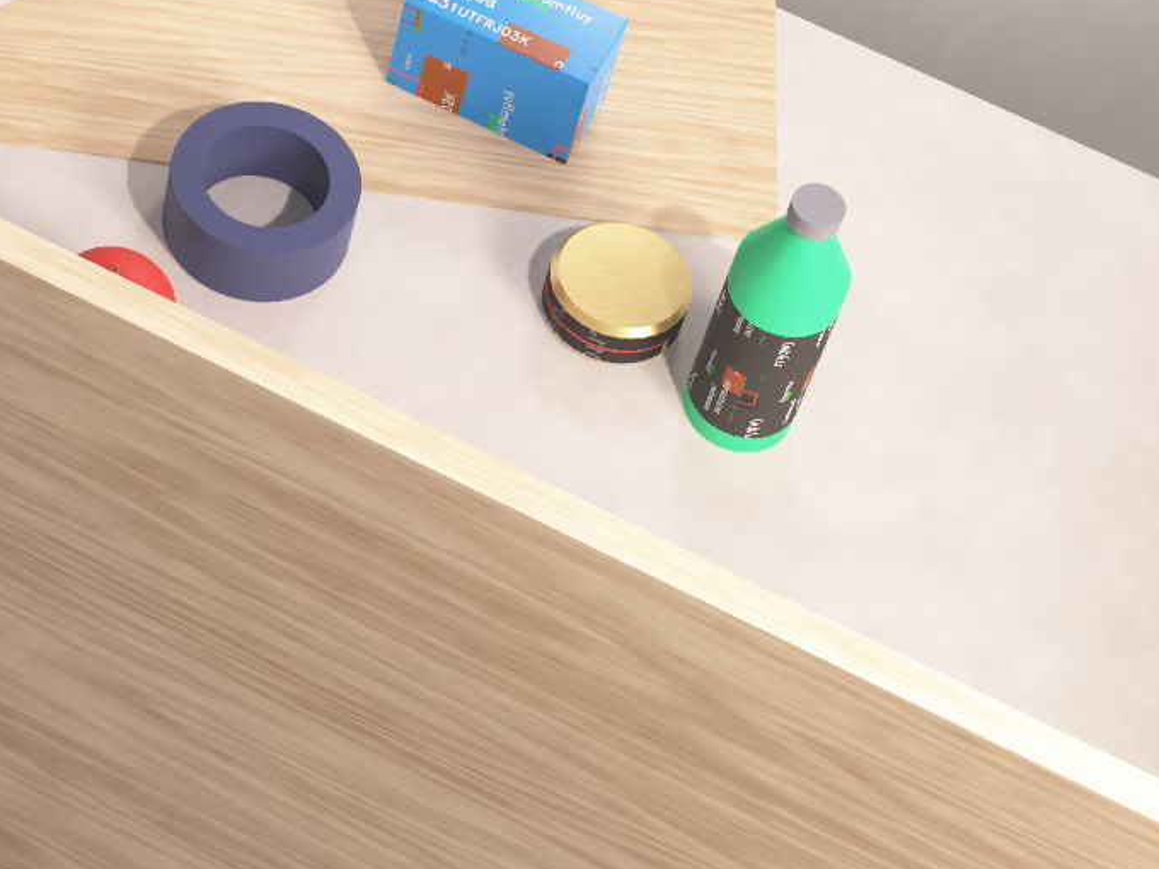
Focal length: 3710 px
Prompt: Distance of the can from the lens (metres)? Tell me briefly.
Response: It's 2.17 m away.

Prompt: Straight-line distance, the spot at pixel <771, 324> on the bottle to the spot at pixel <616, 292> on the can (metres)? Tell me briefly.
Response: I'd say 0.14 m.

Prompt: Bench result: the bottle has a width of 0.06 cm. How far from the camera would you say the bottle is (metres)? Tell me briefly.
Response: I'd say 2.06 m.

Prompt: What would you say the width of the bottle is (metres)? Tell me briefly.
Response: About 0.06 m, going by the photo. Is 0.06 cm a typo?

